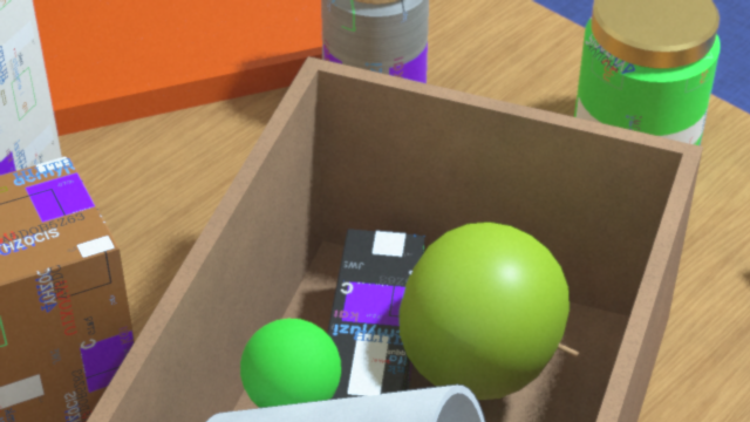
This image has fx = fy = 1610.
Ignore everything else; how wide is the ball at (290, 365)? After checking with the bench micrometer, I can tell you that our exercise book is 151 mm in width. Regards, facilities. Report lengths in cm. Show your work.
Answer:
Distance ~ 67.6 cm
Opposite edges: (240, 367), (338, 356)
Size in the image = sqrt((338 - 240)**2 + (367 - 356)**2) = 99 px
True size = distance * size in the image / focal length = 67.6 * 99 / 1610 = 4.2 cm
